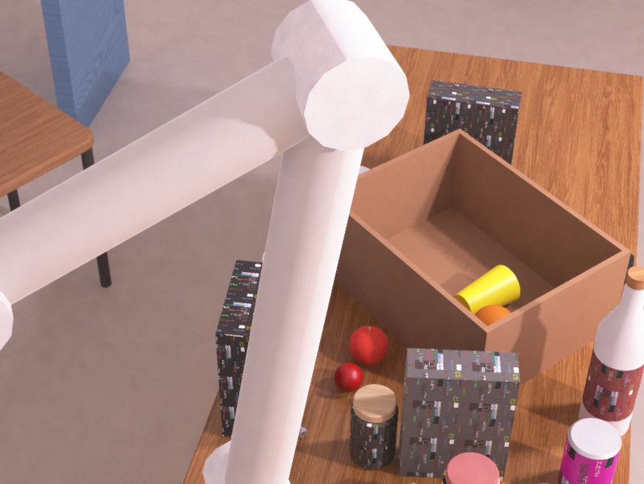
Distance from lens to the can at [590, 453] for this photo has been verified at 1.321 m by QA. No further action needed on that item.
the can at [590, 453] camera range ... 1.321 m.
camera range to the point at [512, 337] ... 1.433 m.
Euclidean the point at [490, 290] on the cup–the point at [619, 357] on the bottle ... 0.251 m.
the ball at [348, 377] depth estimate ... 1.477 m.
